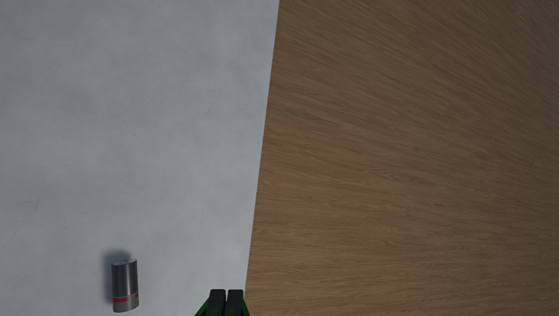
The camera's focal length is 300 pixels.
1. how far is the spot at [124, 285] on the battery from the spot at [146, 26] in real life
Approximately 31.2 cm.
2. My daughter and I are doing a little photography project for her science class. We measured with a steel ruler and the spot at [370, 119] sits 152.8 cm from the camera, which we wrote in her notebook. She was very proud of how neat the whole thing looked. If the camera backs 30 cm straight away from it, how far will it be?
182.8 cm.
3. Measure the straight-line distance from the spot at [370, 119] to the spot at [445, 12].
Approximately 110.2 cm.
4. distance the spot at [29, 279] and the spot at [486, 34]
Approximately 286.3 cm.
